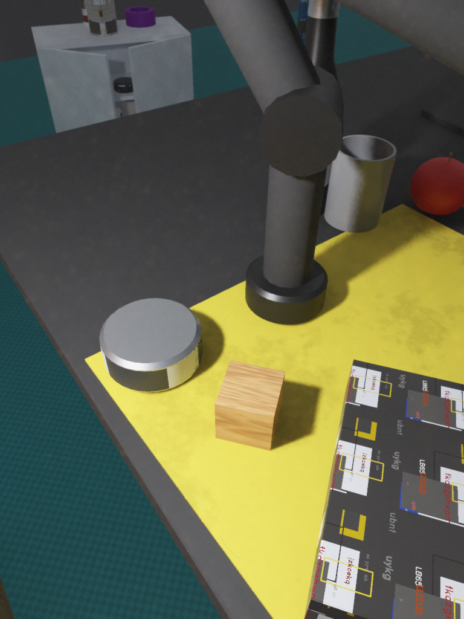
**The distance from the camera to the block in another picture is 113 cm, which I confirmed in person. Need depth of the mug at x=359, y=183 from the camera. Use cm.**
The camera depth at the mug at x=359, y=183 is 54.2 cm.

